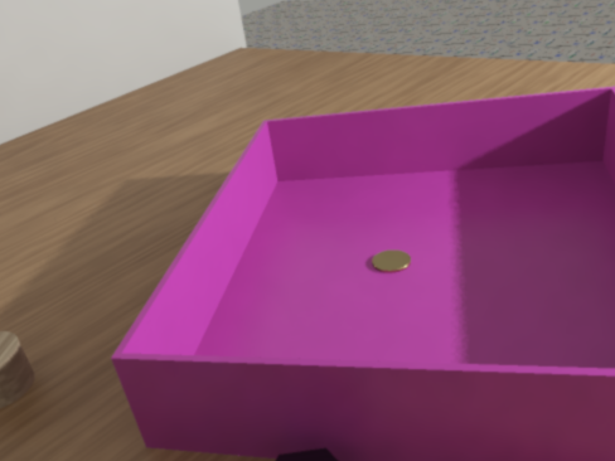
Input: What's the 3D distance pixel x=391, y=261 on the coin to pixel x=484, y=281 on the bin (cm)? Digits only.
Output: 5.4
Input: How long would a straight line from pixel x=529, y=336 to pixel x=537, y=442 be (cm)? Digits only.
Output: 8.2
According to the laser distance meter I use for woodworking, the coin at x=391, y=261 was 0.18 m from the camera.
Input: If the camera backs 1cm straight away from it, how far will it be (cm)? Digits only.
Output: 19
